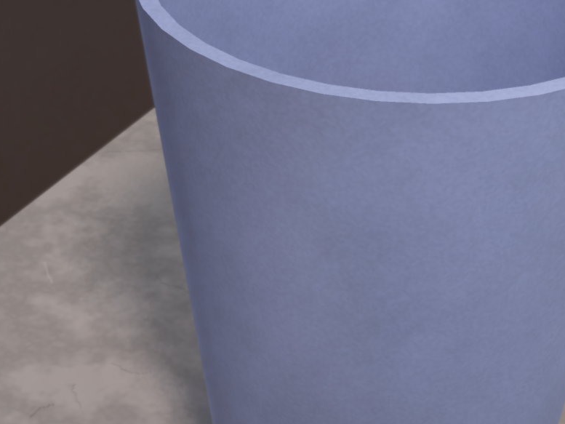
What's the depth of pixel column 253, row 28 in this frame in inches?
12 inches
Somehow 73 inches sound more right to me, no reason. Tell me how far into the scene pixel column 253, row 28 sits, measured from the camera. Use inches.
12 inches
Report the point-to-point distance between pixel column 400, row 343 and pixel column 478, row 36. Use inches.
3 inches
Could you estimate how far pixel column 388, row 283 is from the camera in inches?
10 inches
